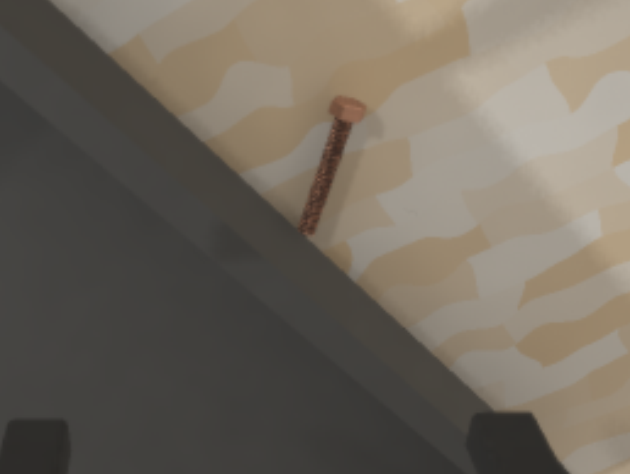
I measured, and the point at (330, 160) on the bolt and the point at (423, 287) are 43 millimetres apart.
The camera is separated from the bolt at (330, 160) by 151 millimetres.
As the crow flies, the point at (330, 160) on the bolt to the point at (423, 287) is 43 millimetres.
